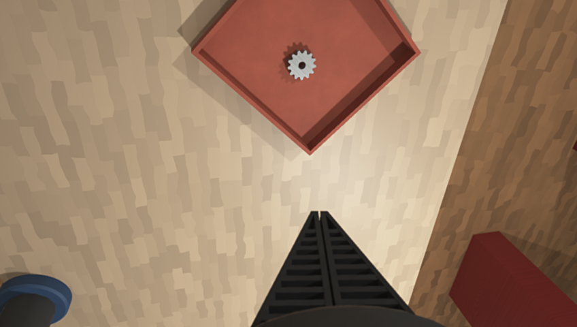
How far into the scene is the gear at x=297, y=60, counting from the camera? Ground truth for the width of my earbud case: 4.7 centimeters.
Roughly 39.2 centimeters.

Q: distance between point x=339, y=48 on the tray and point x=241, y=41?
They're about 11.3 centimeters apart.

